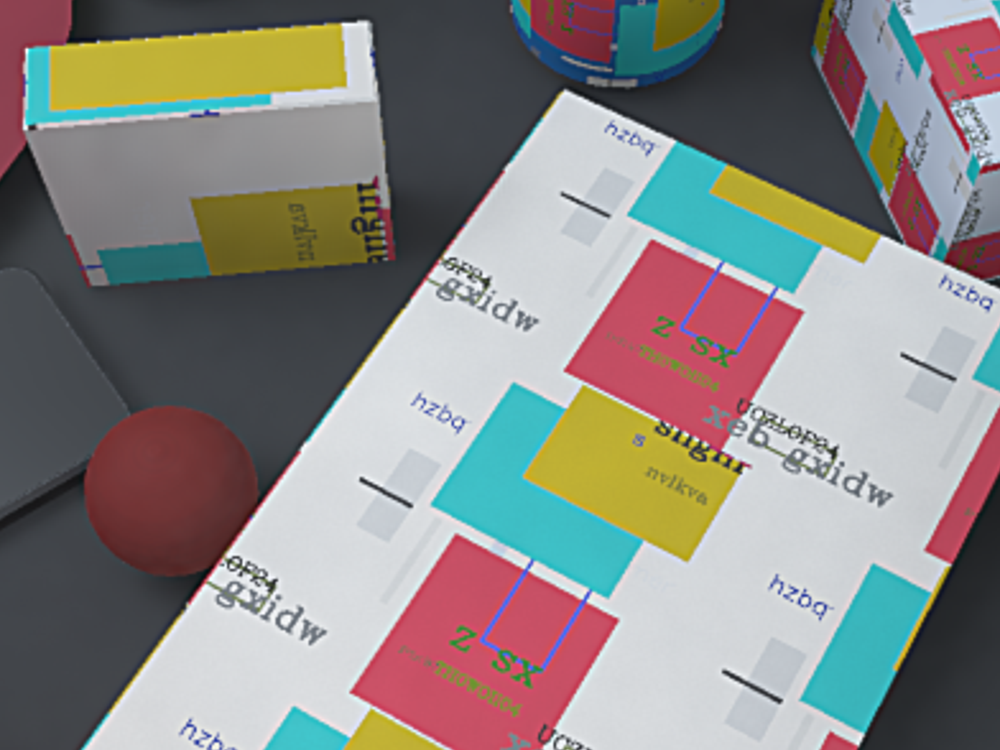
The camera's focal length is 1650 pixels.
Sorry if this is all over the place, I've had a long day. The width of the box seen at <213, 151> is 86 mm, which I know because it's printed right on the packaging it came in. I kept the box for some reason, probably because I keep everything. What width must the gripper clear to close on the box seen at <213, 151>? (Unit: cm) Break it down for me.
Real span ≈ 8.6 cm (your figure)
So the width is 8.6 cm.
